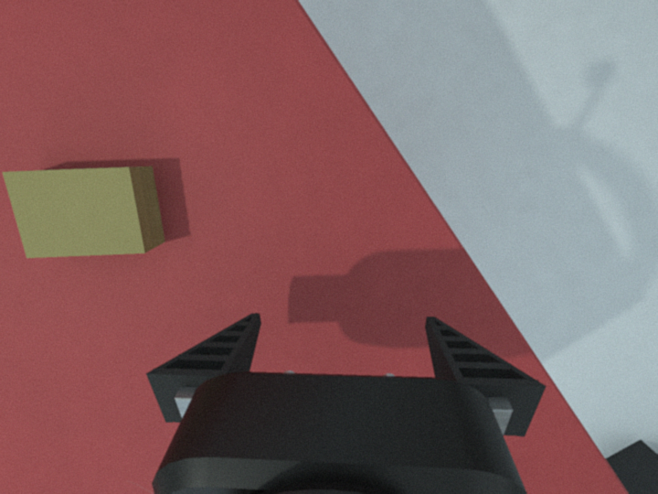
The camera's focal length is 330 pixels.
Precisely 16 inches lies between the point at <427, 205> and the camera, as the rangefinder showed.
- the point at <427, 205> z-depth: 16 inches
